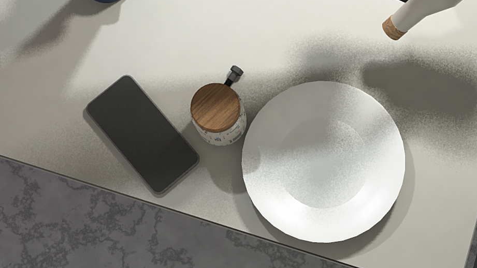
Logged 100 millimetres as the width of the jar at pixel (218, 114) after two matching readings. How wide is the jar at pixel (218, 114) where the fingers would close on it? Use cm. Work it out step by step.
Real size = 10.0 cm (from the question)
Answer: 10.0 cm
